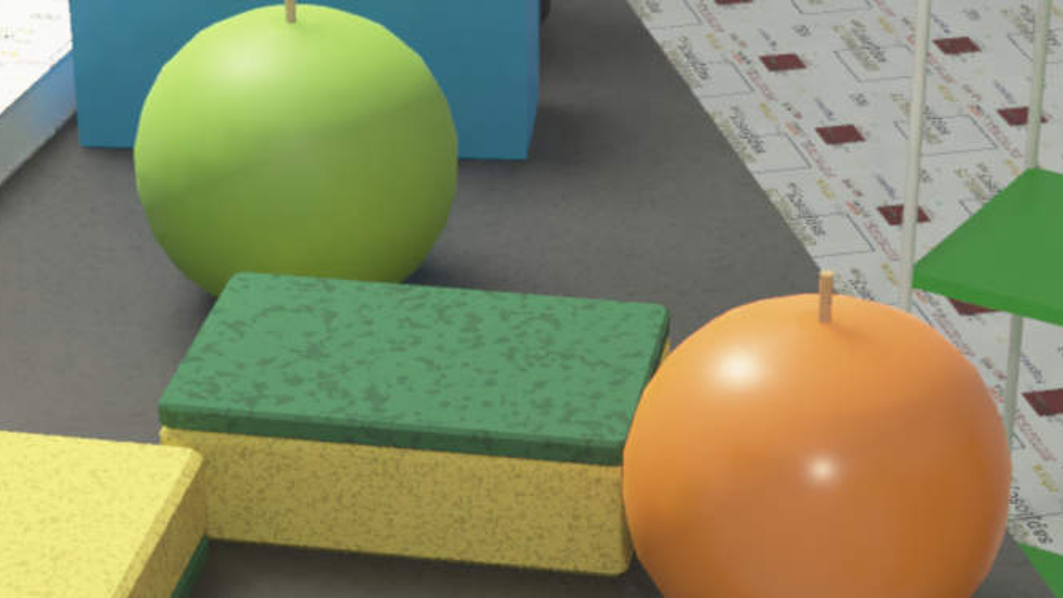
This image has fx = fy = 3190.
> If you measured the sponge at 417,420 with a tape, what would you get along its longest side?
0.098 metres or so.
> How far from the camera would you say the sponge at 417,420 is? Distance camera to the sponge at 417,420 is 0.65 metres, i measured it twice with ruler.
It's 0.65 metres.
